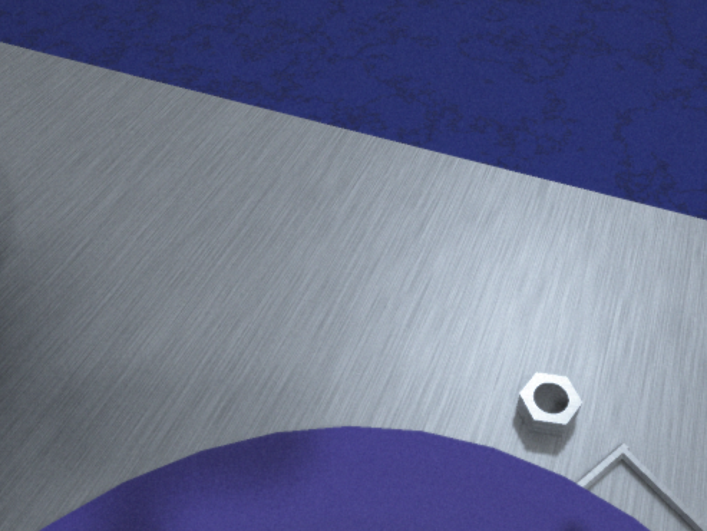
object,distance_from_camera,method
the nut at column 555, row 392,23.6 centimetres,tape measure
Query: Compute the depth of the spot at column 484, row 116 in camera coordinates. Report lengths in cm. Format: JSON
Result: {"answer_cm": 150.1}
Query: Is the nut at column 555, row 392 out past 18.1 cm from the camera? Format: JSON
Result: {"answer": true}
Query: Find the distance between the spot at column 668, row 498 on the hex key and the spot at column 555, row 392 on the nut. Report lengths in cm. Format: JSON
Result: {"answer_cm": 4.8}
